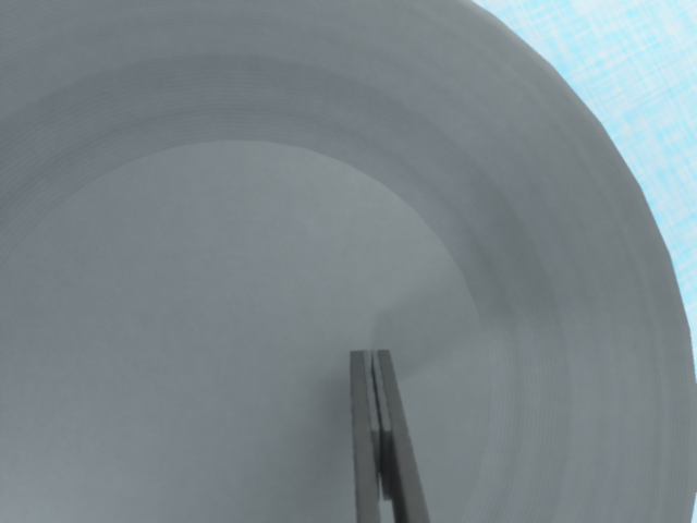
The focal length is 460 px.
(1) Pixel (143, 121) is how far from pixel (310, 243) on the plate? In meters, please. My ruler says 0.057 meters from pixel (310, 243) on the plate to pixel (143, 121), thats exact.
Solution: 0.057
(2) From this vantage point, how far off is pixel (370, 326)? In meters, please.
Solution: 0.135
